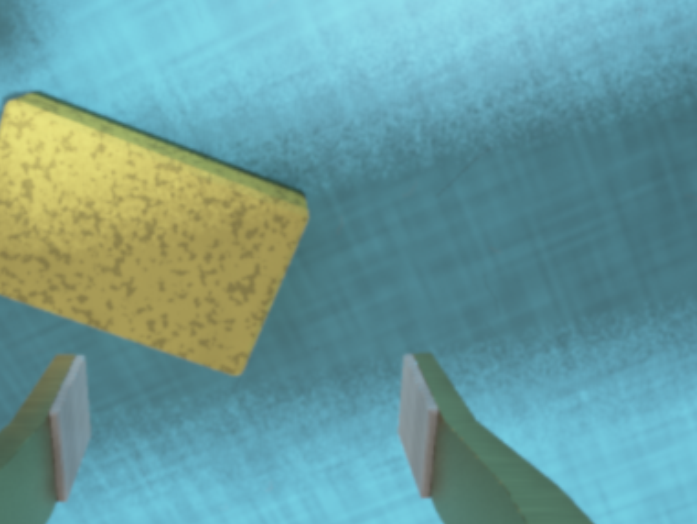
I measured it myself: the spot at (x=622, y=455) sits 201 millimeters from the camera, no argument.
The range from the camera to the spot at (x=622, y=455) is 201 millimeters.
